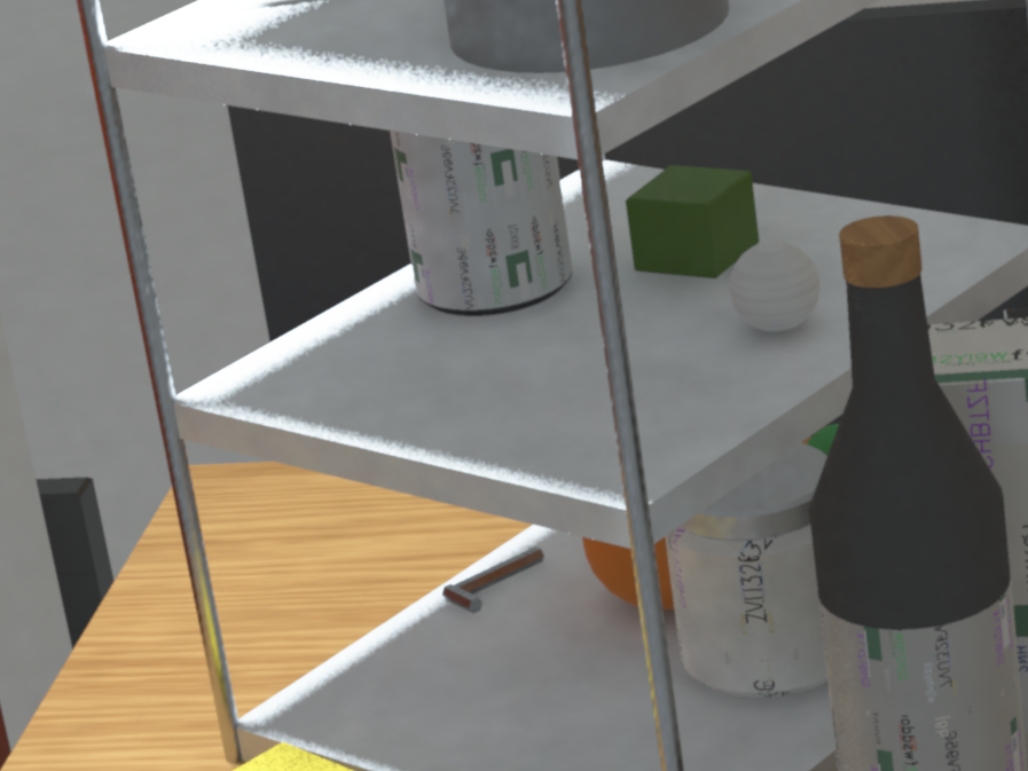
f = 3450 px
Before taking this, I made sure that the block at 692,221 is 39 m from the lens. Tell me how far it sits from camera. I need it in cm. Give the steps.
39 m can't be right, so I'll go by the picture.
Real span ≈ 6.2 cm
Opposite edges: (627, 216), (756, 226)
Span in pixels = √((756 − 627)² + (226 − 216)²) = 129 px
Depth = focal length × real span ÷ span in pixels = 3450 × 6.2 ÷ 129 = 165.8 cm
